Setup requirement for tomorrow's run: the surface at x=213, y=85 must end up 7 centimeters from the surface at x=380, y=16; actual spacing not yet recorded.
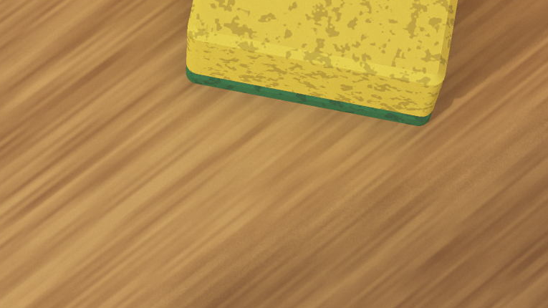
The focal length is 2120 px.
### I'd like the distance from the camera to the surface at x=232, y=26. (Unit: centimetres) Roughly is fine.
Approximately 51 centimeters.

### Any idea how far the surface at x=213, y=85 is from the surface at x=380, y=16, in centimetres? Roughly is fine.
Approximately 5 centimeters.

